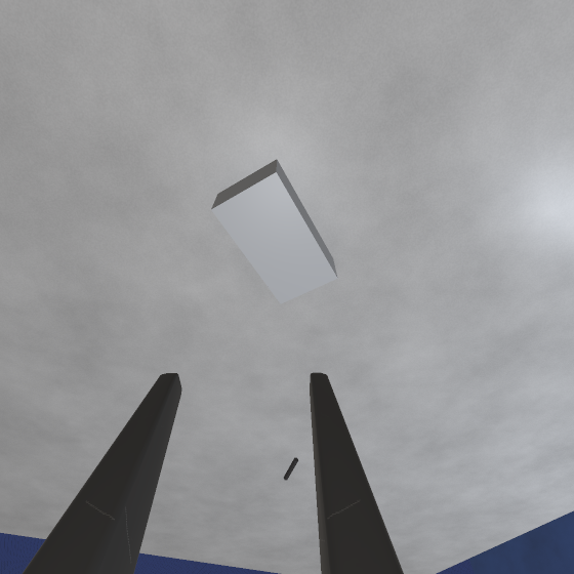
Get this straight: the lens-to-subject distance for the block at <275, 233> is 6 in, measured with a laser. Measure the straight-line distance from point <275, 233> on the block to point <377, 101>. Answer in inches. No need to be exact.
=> 3
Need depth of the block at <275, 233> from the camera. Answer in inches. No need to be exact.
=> 6
